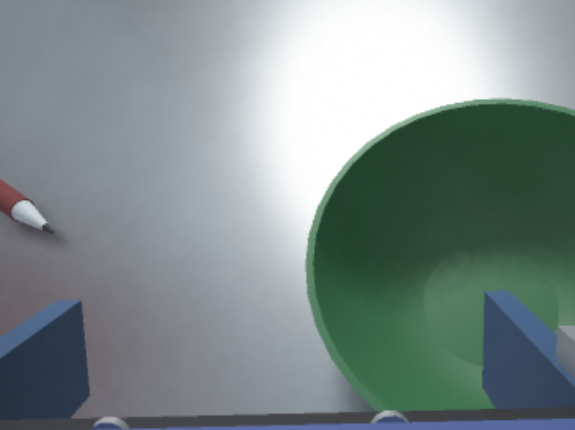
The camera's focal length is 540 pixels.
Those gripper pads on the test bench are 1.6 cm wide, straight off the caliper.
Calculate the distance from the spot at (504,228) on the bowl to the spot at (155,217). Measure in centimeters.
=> approximately 18.6 centimetres
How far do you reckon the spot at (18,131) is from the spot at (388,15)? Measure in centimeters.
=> approximately 25.7 centimetres
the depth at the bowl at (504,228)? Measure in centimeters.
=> approximately 24.8 centimetres
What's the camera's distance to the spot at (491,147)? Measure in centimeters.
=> approximately 23.9 centimetres
